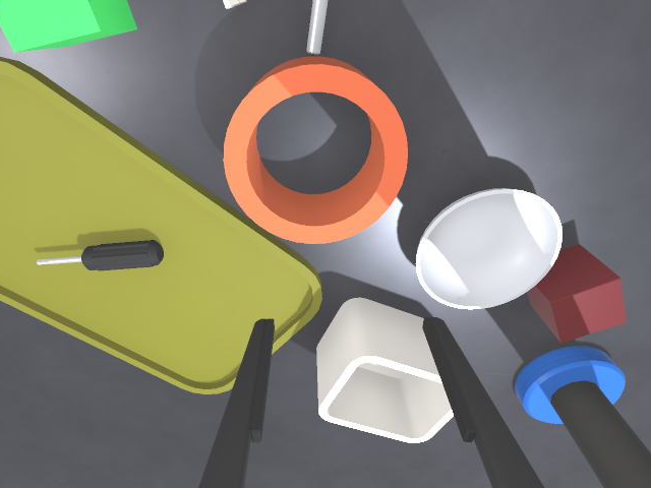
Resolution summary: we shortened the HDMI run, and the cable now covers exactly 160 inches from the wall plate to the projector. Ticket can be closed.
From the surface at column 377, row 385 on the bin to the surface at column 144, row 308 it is 8.6 inches.
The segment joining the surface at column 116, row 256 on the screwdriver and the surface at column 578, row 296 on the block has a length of 12.8 inches.
